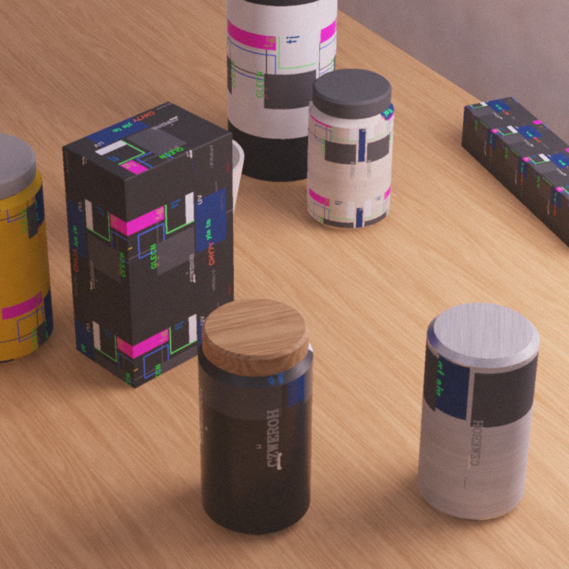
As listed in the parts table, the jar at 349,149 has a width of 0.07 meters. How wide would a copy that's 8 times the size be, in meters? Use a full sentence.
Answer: Going by the figure you gave, it's 0.56 meters.
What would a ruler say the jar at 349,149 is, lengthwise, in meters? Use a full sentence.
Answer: The true length of the jar at 349,149, not its pixel size, is 0.14 meters.
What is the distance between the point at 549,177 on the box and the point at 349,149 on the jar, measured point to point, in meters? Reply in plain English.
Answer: Straight-line distance, the point at 549,177 on the box to the point at 349,149 on the jar: 0.18 meters.
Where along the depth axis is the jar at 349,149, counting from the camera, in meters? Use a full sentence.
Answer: In camera coordinates, the jar at 349,149 has a depth of 1.44 meters.
